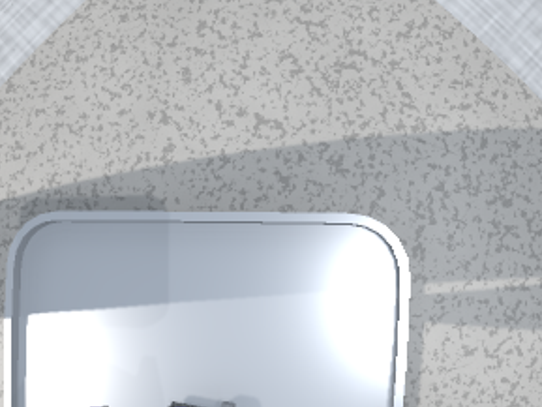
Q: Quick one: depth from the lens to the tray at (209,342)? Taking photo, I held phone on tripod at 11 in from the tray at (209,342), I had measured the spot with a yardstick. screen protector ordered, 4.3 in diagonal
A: It's 11 in.
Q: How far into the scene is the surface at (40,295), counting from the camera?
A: Depth: 11.4 in.
